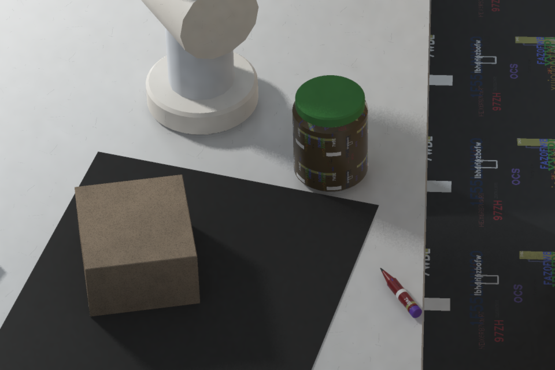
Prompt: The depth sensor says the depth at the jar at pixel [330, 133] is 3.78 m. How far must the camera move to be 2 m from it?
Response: 1.78 m

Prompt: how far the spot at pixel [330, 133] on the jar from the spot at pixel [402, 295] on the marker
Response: 0.29 m

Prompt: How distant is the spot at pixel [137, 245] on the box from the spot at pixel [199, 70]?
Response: 0.42 m

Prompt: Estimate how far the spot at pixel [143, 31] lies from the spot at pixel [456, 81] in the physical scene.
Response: 1.53 m

